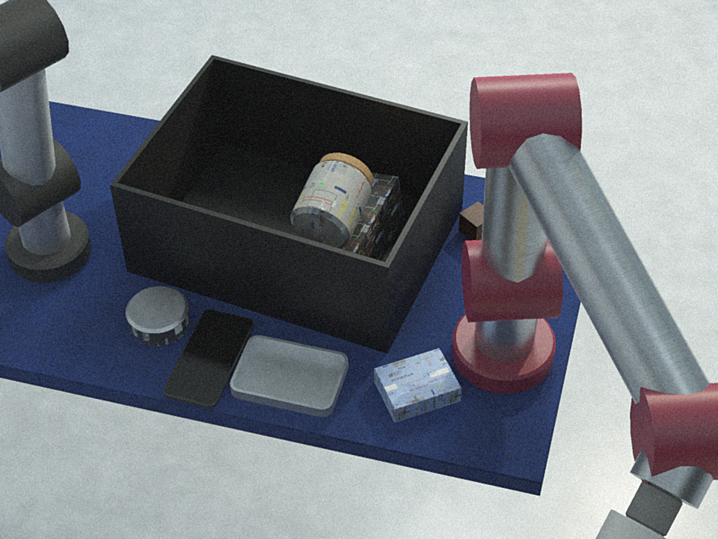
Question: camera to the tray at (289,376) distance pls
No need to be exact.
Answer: 1.8 m

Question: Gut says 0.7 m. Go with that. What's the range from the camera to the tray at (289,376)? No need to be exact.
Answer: 1.8 m

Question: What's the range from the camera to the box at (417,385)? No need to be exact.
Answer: 1.7 m

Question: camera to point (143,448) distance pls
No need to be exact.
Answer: 2.5 m

